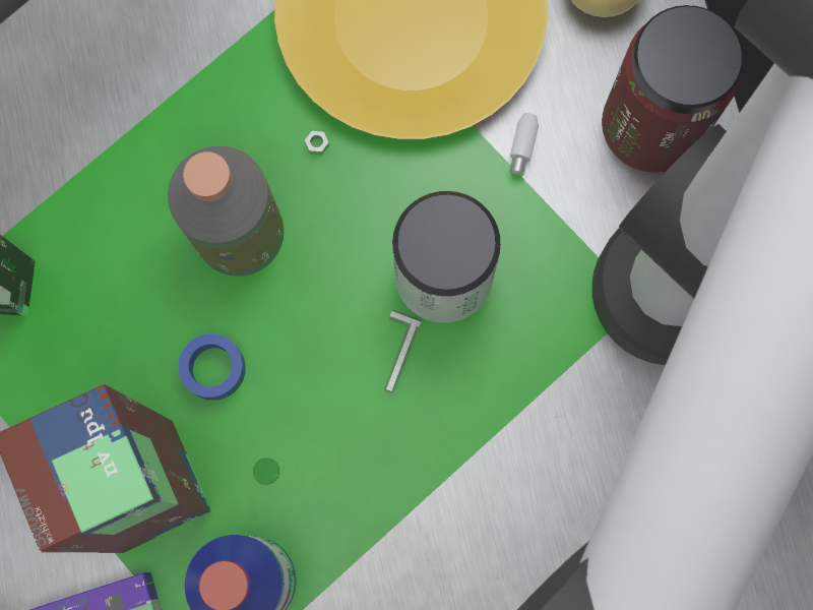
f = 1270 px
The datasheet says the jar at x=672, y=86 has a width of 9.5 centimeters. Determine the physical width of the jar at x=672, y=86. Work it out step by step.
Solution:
True size = 9.5 cm (your figure)
Answer: 9.5 cm
